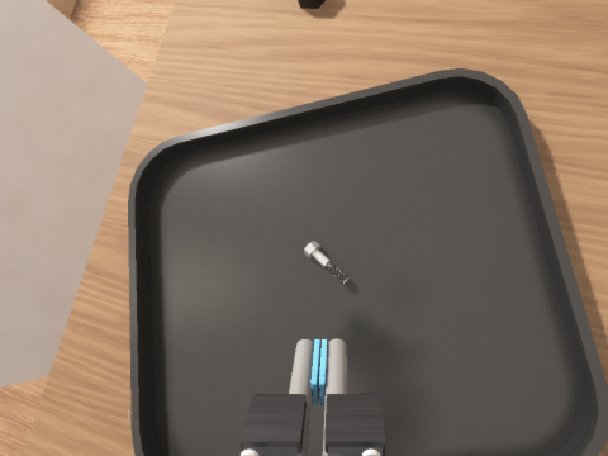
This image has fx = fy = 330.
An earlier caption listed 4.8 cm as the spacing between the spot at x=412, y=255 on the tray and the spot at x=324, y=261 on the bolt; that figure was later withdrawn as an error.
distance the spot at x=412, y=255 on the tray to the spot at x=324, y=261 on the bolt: 5.5 cm.
